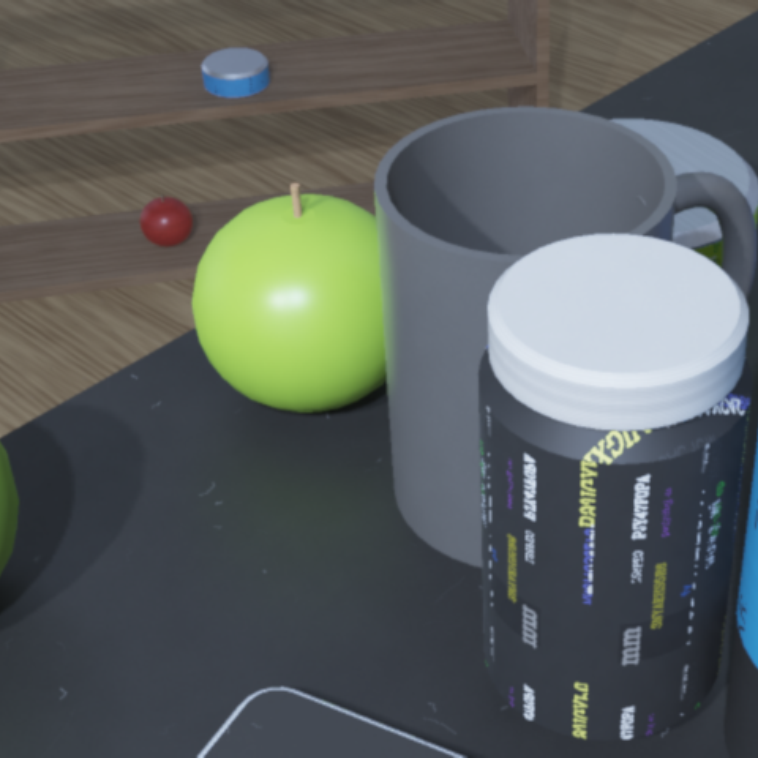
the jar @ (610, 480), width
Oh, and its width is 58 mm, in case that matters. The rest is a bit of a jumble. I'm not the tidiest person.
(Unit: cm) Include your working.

True size ≈ 5.8 cm (given)
No estimate is needed, so the answer is 5.8 cm.
